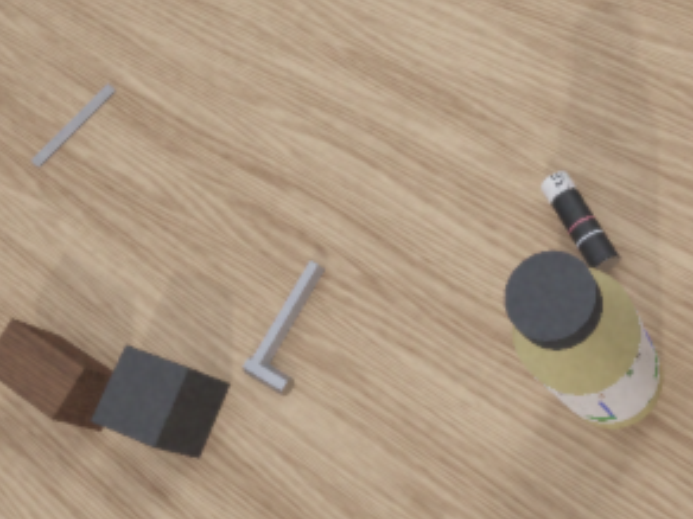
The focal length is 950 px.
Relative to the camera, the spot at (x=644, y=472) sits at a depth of 386 mm.
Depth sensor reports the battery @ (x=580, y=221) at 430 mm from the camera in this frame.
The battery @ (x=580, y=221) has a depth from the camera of 430 mm.
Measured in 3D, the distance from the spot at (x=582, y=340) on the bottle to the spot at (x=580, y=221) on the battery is 136 mm.
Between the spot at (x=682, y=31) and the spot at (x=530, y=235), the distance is 129 mm.
